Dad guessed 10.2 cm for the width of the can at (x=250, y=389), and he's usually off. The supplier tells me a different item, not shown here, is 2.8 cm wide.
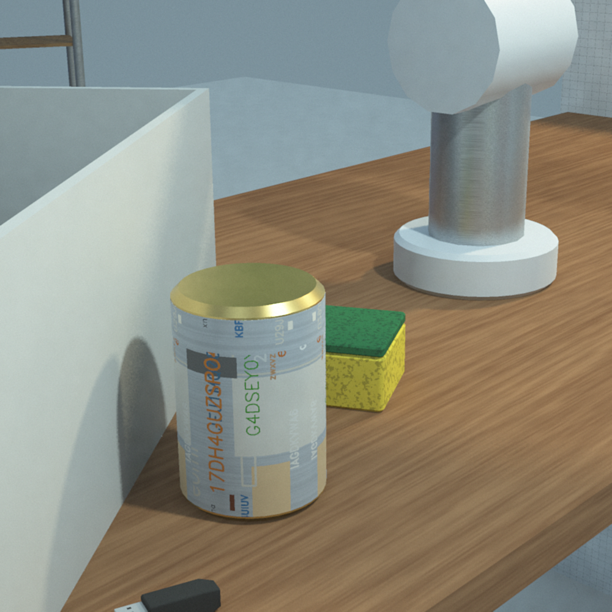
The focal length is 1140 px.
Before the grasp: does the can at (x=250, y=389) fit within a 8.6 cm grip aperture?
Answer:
Yes
